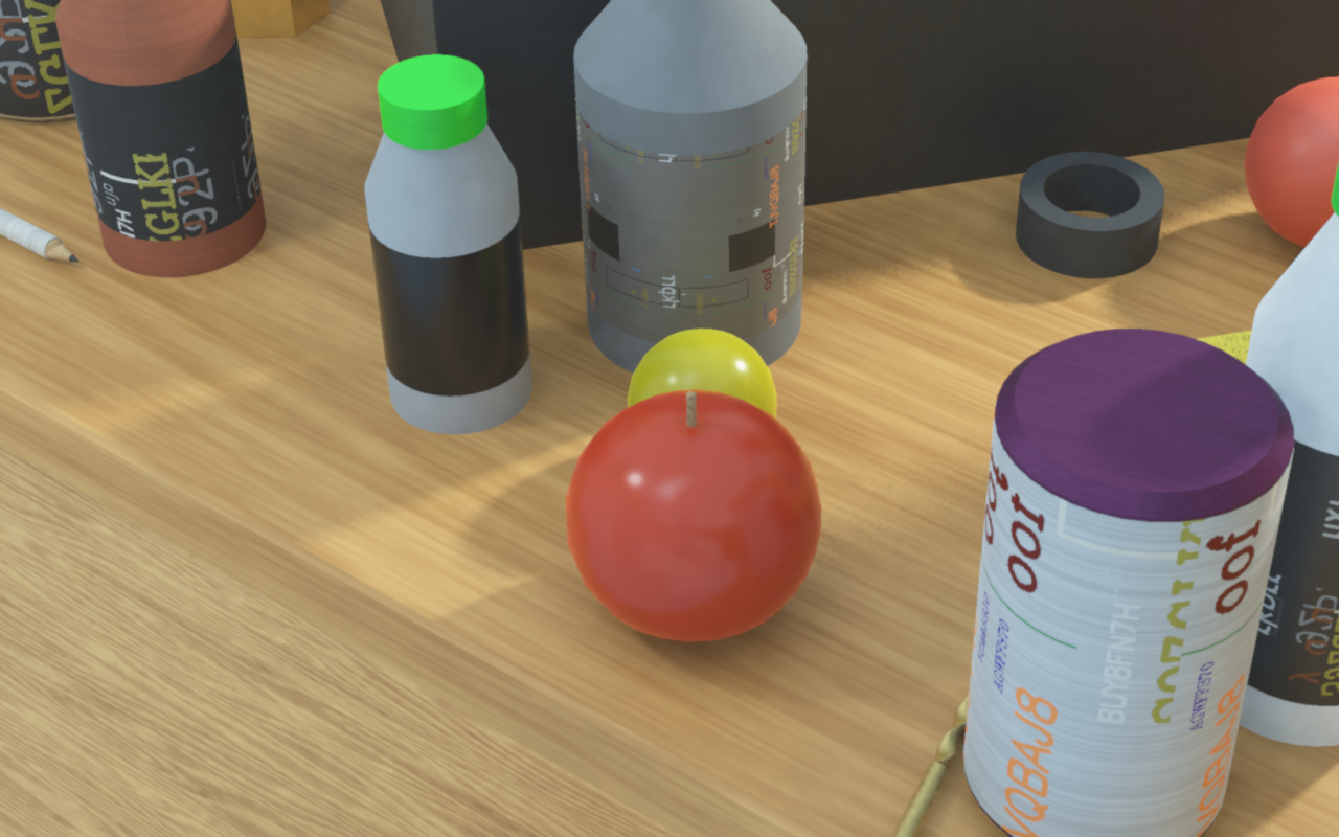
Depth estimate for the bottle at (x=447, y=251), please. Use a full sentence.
The z-distance from the camera to the bottle at (x=447, y=251) is 0.655 metres.
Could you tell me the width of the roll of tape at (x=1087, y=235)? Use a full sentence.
The physical width of the roll of tape at (x=1087, y=235) comes out to 0.046 metres.
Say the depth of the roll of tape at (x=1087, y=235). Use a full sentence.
Measured from the camera, the roll of tape at (x=1087, y=235) is 0.743 metres away.
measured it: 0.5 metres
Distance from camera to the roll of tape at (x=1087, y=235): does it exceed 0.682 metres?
no
